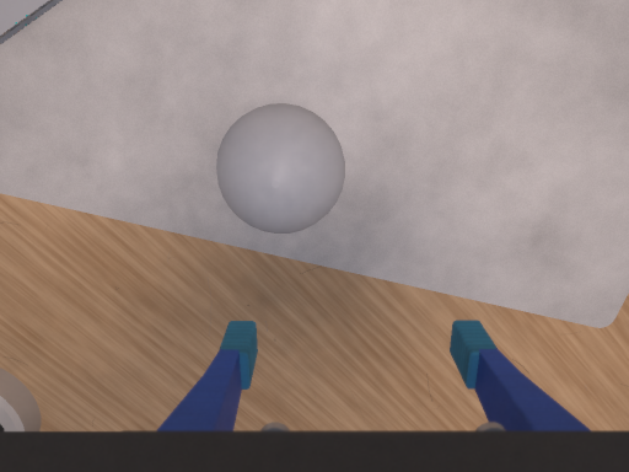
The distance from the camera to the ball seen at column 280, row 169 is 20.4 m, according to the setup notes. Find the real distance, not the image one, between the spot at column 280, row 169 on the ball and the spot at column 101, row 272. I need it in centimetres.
16.4 centimetres.
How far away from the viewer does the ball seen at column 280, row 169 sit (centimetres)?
About 20.4 centimetres, going by the photo. Is 20.4 m a typo?
